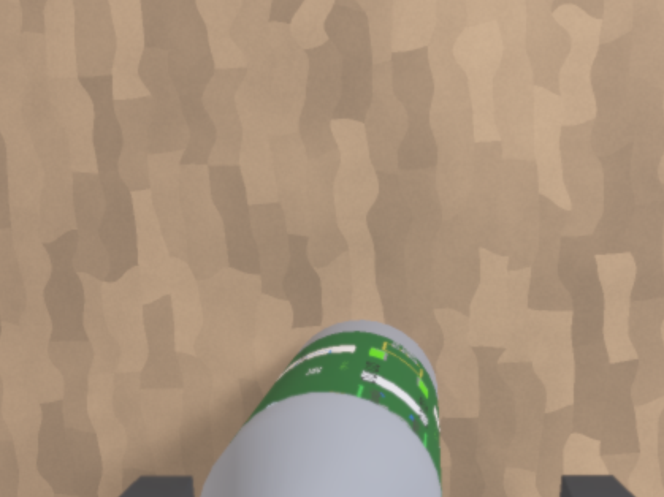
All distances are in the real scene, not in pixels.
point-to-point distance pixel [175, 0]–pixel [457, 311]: 116 millimeters.
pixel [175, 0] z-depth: 199 millimeters.
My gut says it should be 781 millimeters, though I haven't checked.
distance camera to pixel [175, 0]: 199 millimeters.
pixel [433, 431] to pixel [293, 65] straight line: 106 millimeters.
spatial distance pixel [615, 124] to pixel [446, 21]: 53 millimeters.
